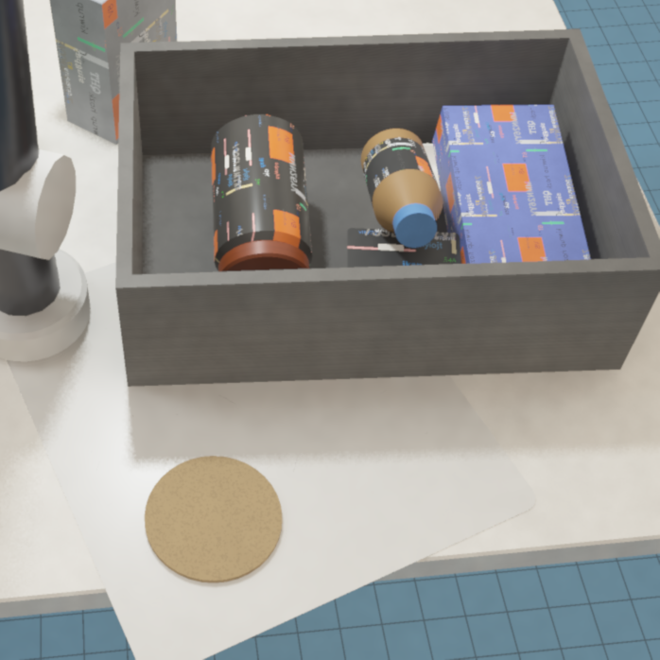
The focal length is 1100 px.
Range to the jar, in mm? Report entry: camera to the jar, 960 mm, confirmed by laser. 960mm
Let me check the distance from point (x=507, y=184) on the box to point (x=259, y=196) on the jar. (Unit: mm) about 225mm
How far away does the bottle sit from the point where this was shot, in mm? about 939mm
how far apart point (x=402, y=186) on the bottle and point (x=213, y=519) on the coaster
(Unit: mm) about 323mm
